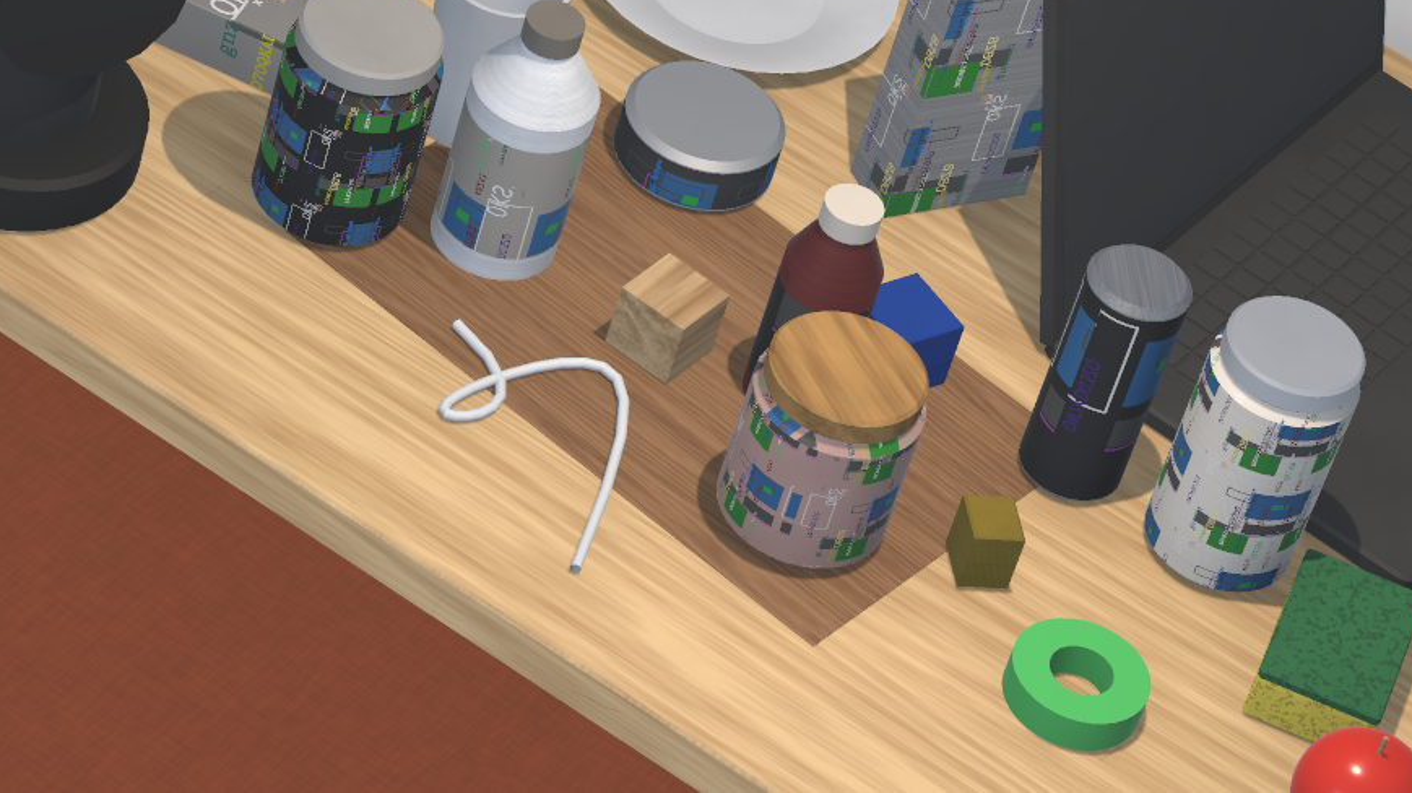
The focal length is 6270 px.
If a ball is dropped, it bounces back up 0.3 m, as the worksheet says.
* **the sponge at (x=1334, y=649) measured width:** 0.06 m
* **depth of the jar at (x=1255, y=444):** 3.02 m
